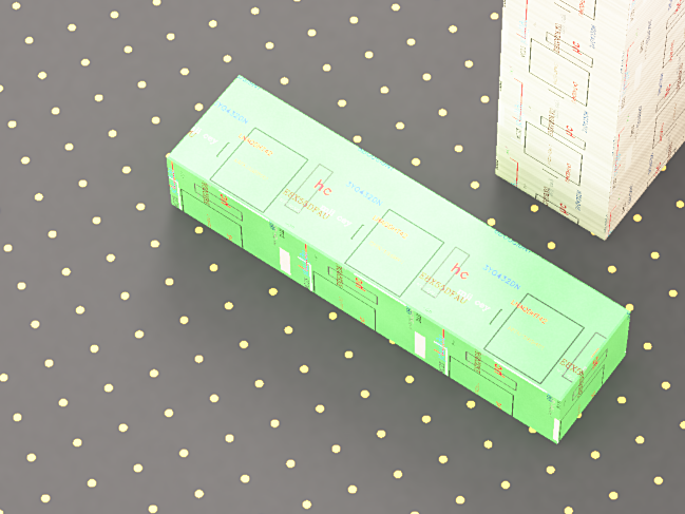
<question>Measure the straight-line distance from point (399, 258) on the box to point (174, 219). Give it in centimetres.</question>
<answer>11 cm.</answer>
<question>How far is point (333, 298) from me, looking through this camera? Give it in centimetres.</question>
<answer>130 cm.</answer>
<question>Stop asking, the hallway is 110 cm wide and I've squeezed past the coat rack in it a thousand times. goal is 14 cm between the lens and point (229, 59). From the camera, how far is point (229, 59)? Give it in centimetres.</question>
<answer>137 cm.</answer>
